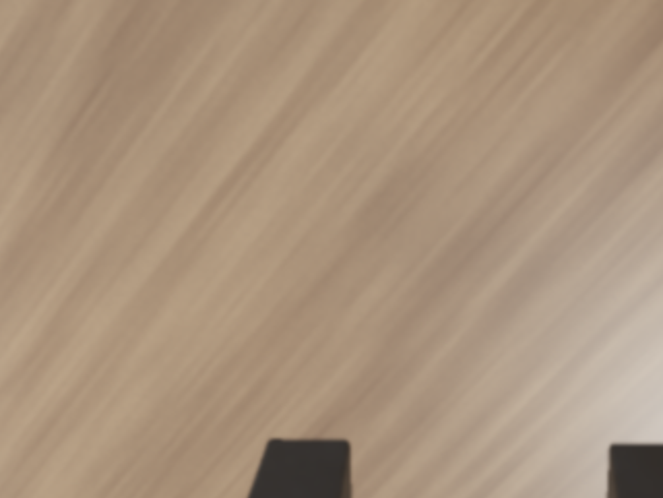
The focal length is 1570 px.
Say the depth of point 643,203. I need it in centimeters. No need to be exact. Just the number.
18
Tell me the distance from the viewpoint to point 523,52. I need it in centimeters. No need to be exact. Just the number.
17
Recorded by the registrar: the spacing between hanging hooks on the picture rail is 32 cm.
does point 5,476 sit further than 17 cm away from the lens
yes
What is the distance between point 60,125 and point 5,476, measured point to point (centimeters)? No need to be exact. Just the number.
6
